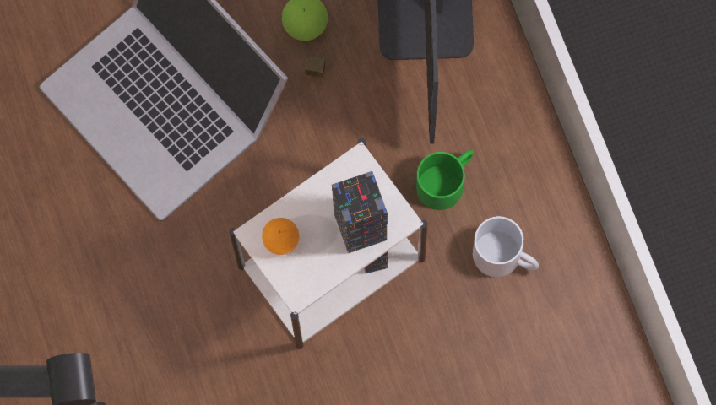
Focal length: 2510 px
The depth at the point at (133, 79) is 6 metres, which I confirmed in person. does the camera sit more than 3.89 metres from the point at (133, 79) yes
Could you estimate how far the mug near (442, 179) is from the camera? ~5.94 metres
